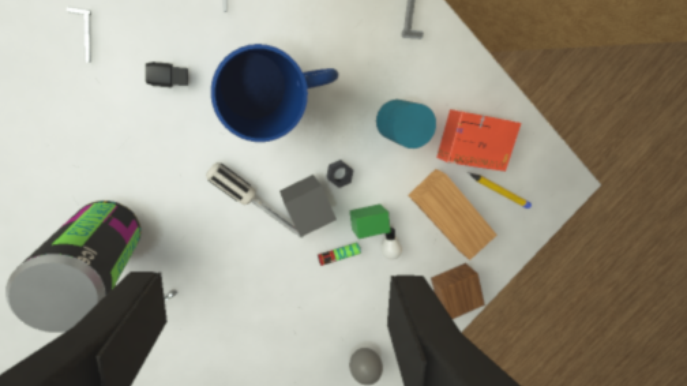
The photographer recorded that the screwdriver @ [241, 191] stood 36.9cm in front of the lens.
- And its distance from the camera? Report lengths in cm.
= 36.9
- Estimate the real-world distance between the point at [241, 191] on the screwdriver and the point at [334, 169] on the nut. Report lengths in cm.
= 10.1
